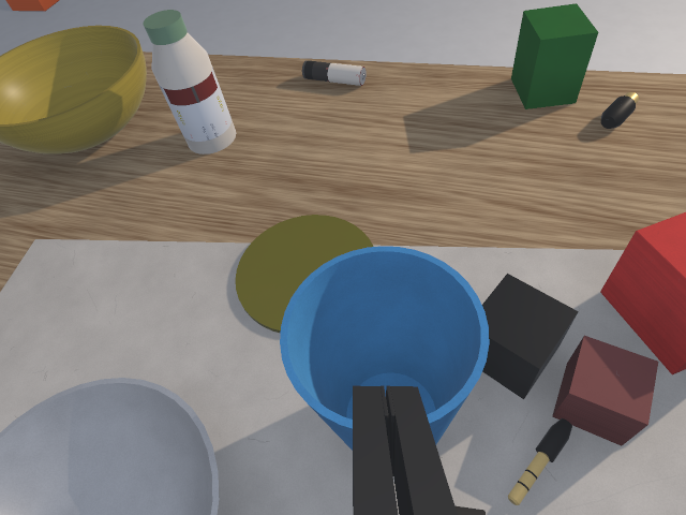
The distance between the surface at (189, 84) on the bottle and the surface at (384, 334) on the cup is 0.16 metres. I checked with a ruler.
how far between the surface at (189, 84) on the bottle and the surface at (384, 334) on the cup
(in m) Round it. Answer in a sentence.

The vector from the surface at (189, 84) on the bottle to the surface at (384, 334) on the cup has a length of 0.16 metres.

